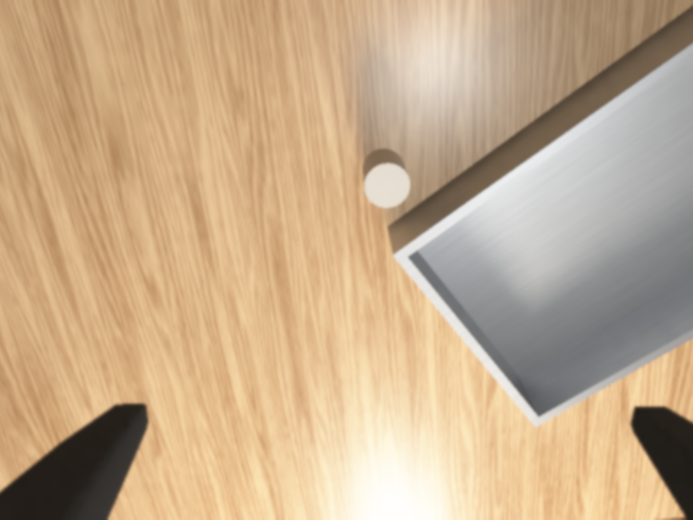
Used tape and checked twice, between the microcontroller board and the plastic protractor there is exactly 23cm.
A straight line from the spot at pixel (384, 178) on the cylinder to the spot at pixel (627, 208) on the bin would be 18cm long.
